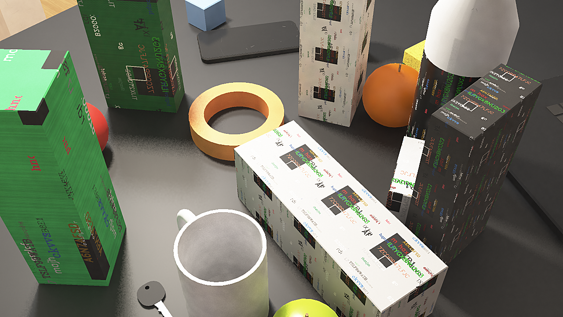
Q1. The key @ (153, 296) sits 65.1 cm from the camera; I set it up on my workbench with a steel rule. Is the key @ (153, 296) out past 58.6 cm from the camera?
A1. Yes.

